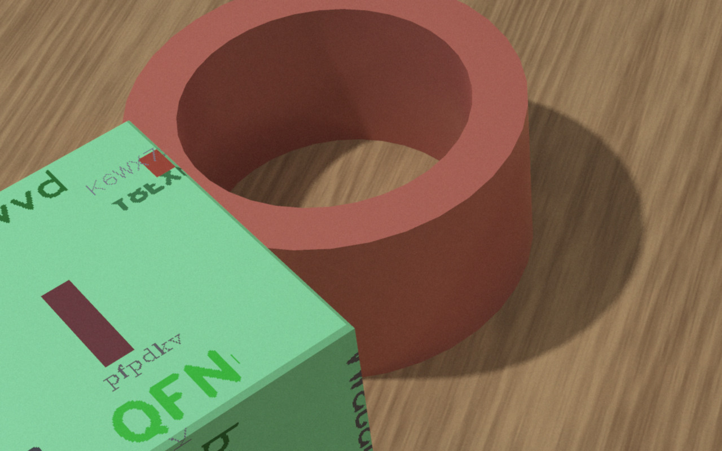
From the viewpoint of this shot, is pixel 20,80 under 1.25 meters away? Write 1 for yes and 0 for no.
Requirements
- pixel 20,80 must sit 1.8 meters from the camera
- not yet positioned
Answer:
1
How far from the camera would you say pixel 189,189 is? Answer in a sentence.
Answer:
I'd estimate 0.27 meters.
